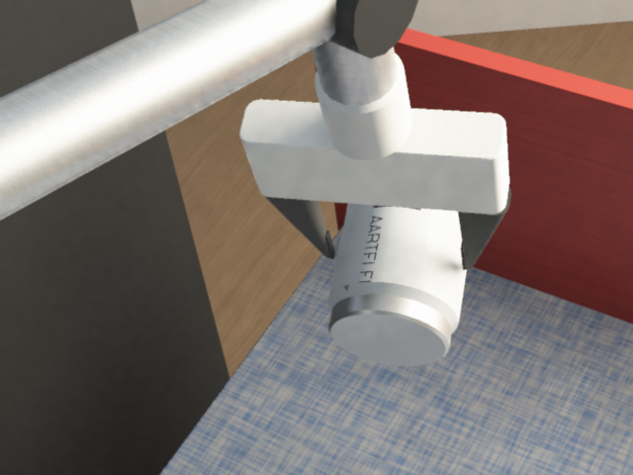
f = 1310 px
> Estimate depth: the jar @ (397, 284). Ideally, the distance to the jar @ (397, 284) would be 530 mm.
814 mm
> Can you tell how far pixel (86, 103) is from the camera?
510 mm
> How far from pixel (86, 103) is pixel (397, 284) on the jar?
344 mm
